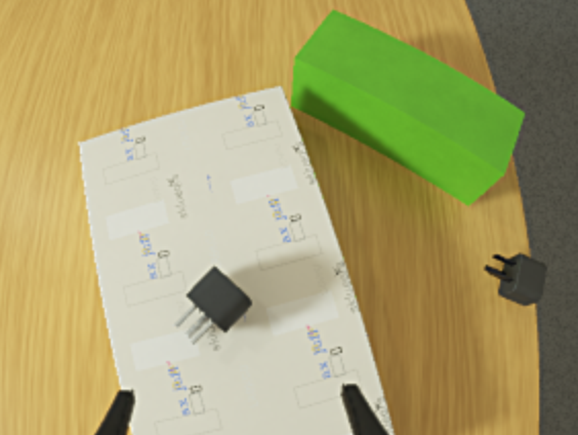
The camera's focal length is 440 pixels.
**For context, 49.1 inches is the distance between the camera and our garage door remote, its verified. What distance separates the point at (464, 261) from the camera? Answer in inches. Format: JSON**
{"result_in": 11.9}

